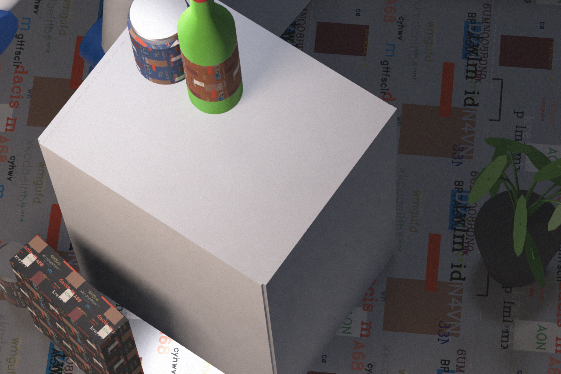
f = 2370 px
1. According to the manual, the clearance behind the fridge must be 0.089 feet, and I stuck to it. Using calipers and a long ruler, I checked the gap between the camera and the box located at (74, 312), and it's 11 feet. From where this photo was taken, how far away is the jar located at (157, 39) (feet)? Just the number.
10.2
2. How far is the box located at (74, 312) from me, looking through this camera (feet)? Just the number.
11
